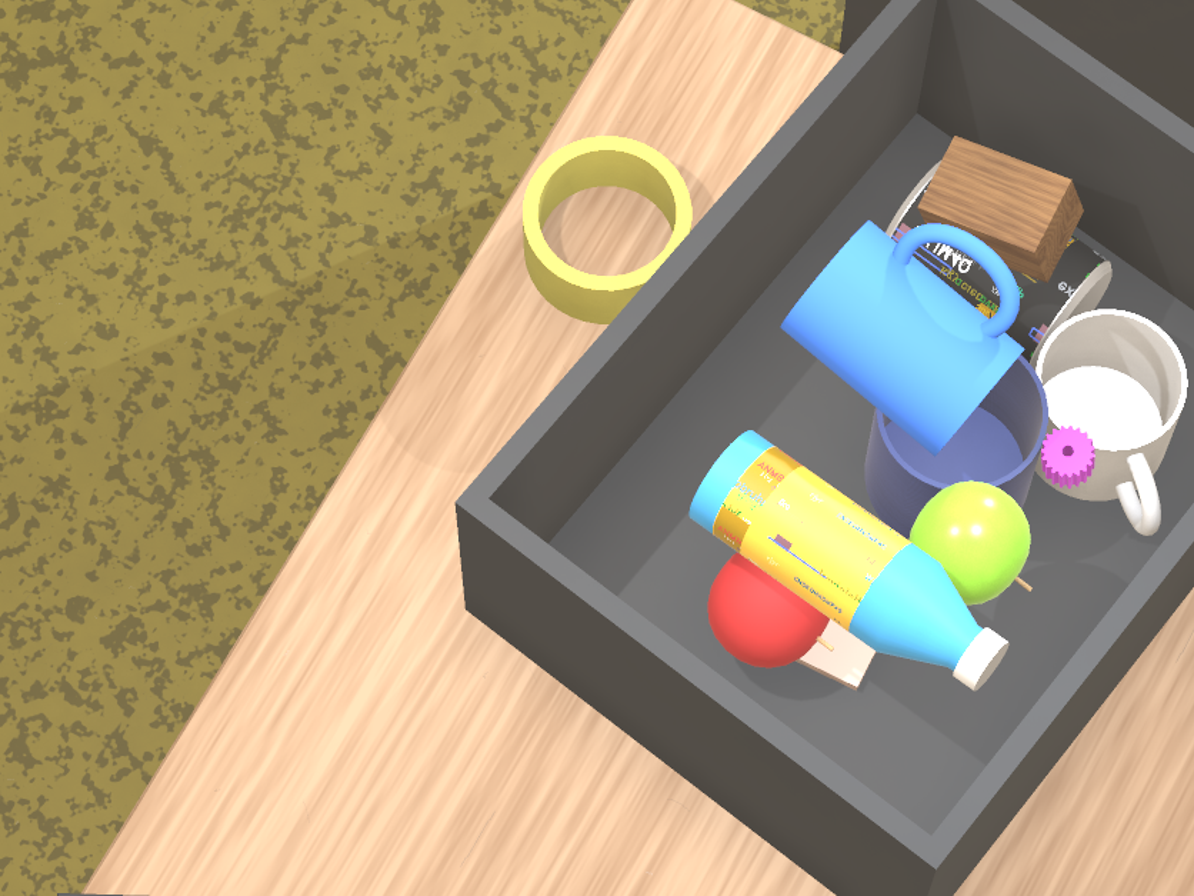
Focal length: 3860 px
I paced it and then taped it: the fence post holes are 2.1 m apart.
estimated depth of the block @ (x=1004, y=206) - 2 m
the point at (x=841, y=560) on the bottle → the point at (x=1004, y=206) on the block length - 0.2 m
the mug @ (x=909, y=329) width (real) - 0.1 m
